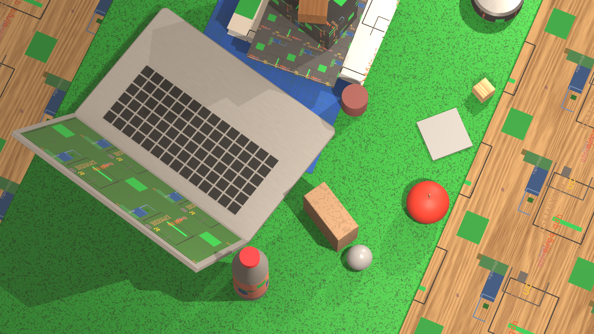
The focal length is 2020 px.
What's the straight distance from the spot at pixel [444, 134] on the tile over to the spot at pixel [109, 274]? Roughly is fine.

approximately 57 cm

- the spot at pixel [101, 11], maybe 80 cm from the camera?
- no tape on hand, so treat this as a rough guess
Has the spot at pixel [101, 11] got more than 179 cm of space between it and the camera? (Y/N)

Y

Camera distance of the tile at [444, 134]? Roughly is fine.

approximately 318 cm

